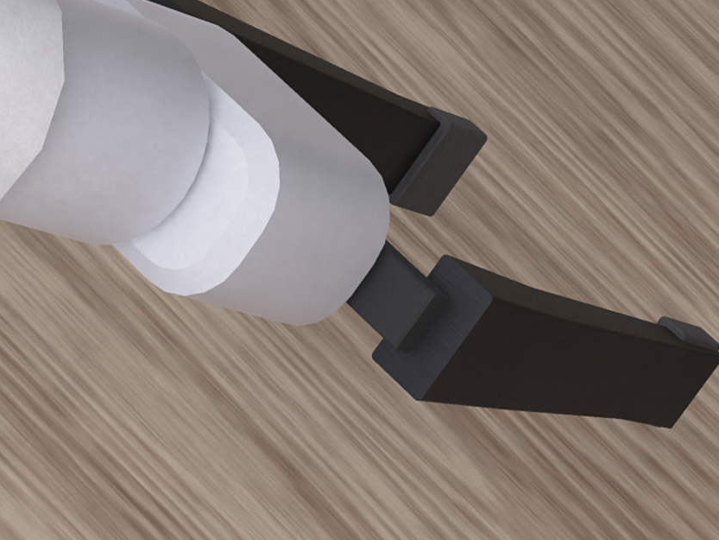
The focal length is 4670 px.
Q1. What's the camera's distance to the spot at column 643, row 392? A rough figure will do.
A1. Approximately 1.01 meters

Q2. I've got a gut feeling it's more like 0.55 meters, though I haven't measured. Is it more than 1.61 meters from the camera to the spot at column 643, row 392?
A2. Nope

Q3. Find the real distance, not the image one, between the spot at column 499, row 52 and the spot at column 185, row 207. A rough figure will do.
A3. Approximately 0.33 meters

